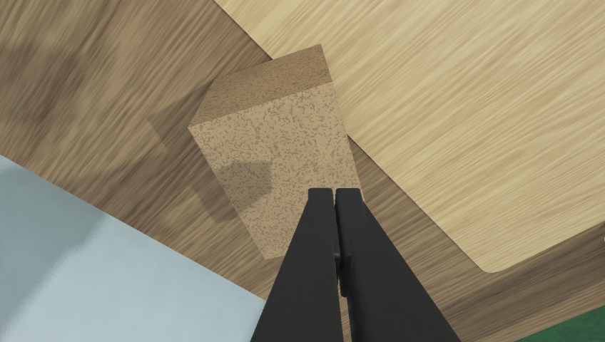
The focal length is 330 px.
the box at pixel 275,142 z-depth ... 0.15 m
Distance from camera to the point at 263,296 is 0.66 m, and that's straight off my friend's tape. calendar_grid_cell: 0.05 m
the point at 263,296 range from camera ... 0.66 m
